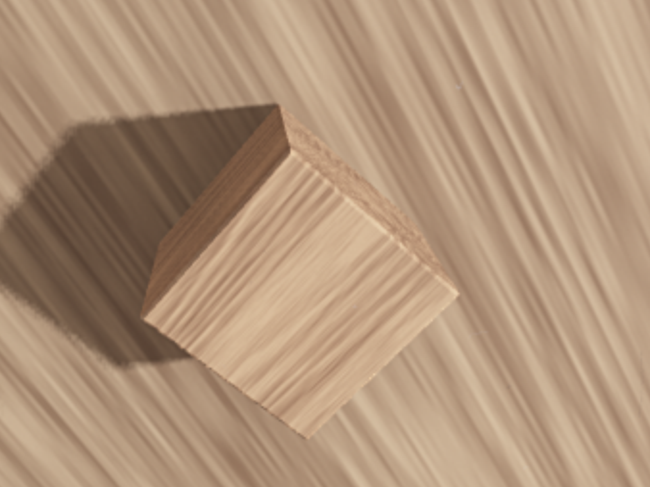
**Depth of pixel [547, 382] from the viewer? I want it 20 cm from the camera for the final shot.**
24 cm

